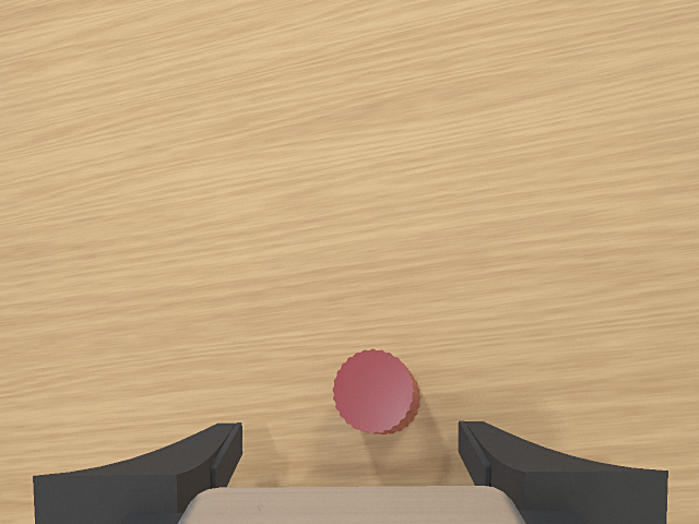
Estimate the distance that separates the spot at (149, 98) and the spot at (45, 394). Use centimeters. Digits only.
14.6
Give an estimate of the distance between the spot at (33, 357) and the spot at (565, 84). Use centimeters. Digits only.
25.1
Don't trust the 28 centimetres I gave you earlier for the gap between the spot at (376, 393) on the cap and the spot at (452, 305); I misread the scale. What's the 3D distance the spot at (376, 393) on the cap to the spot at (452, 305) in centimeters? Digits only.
4.9
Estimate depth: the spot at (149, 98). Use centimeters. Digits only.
24.7
